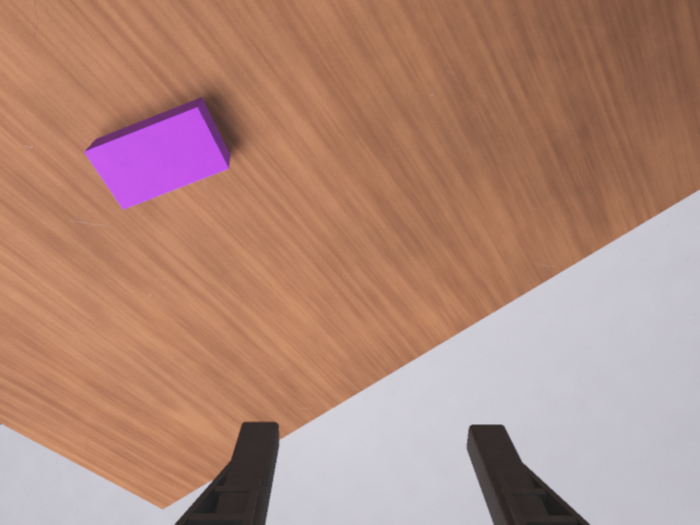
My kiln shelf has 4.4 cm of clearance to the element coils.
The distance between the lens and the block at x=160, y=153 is 17.5 cm.
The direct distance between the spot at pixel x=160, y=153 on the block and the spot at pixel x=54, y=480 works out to 155.8 cm.
